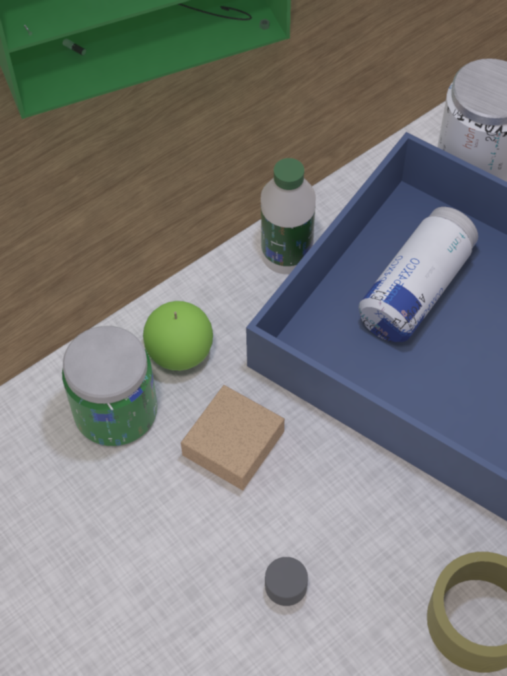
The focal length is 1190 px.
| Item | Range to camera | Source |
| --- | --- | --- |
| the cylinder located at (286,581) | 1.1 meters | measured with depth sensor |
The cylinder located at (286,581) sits 1.1 meters from the camera.
